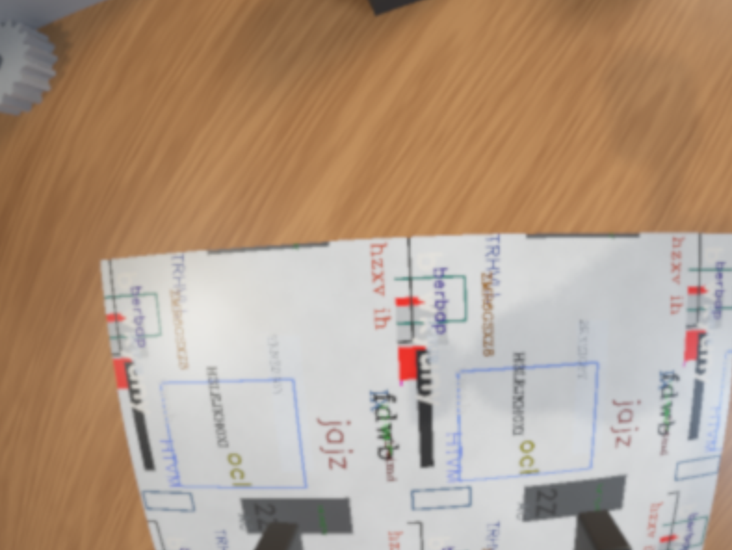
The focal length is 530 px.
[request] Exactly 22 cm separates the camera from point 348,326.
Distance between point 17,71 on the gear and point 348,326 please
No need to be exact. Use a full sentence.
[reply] Point 17,71 on the gear and point 348,326 are 19 cm apart.
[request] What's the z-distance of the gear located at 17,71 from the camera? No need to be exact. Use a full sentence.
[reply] The camera depth at the gear located at 17,71 is 19 cm.
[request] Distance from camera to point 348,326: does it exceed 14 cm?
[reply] Yes
